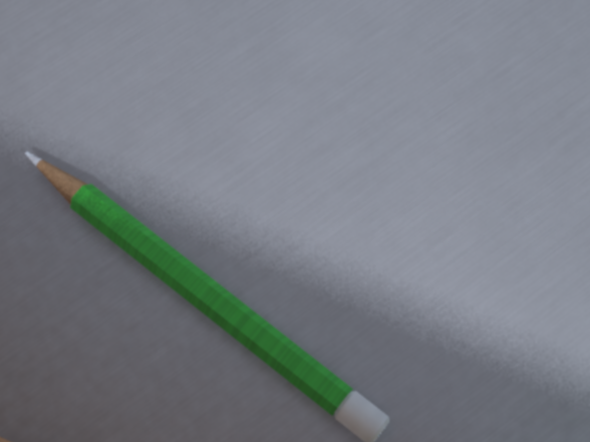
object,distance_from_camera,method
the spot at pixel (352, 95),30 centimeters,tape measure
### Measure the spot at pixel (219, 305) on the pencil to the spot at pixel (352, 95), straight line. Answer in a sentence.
I get 8 centimeters.

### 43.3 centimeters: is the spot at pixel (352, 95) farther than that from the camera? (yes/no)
No.

